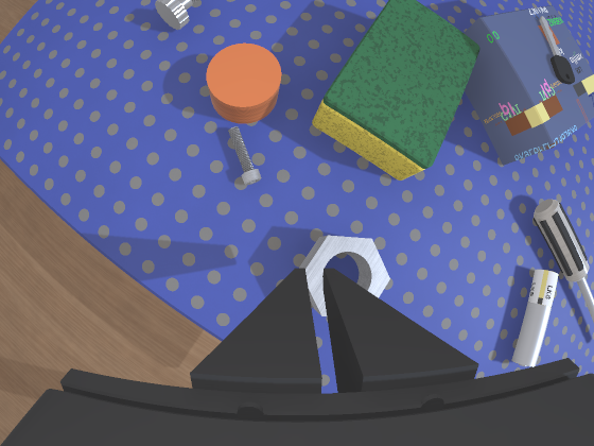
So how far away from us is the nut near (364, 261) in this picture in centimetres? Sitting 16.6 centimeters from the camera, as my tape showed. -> The nut near (364, 261) is at a depth of 16.6 cm.
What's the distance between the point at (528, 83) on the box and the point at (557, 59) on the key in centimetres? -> Measured point to point, the point at (528, 83) on the box and the point at (557, 59) on the key are 4.1 cm apart.
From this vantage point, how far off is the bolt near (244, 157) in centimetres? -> In camera coordinates, the bolt near (244, 157) has a depth of 17.1 cm.
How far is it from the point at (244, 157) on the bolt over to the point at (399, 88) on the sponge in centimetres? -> The straight-line distance between the point at (244, 157) on the bolt and the point at (399, 88) on the sponge is 8.6 cm.
